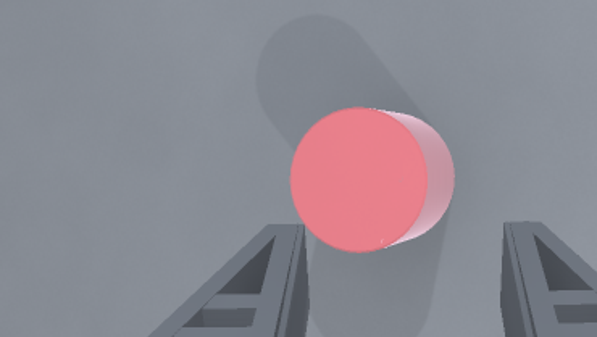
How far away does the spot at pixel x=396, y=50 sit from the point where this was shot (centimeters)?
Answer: Seen from the camera, the spot at pixel x=396, y=50 lies at a depth of 21.7 centimeters.
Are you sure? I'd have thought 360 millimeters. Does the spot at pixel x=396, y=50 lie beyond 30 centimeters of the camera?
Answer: no
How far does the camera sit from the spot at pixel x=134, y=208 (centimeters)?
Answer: The range from the camera to the spot at pixel x=134, y=208 is 24.6 centimeters.
